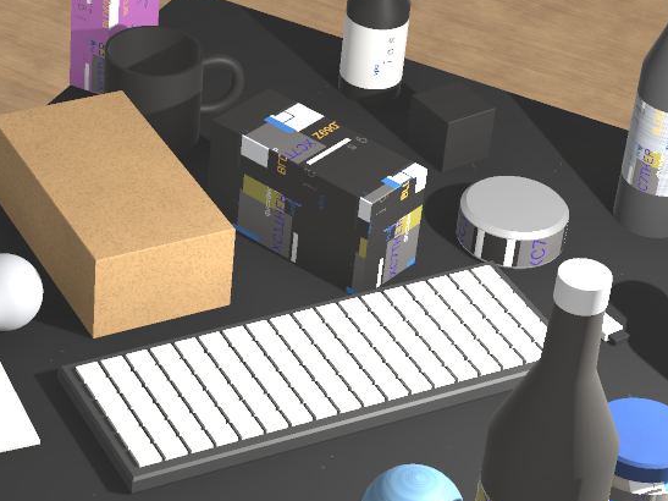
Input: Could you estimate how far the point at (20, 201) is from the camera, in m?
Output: approximately 1.72 metres
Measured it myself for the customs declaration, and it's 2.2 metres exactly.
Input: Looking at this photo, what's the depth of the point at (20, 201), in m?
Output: 2.2 metres
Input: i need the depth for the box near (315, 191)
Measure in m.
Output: approximately 2.16 metres
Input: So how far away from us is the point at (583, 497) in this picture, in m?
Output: approximately 1.65 metres
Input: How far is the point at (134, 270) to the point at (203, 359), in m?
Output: approximately 0.11 metres
